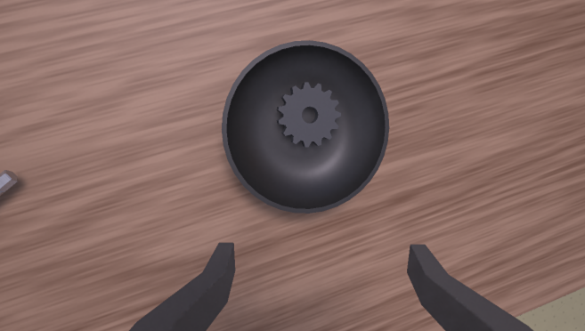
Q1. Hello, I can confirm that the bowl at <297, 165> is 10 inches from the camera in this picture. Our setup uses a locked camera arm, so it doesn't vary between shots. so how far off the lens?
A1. Depth: 10 inches.

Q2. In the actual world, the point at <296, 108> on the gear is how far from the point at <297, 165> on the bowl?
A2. Straight line: 1.5 inches.

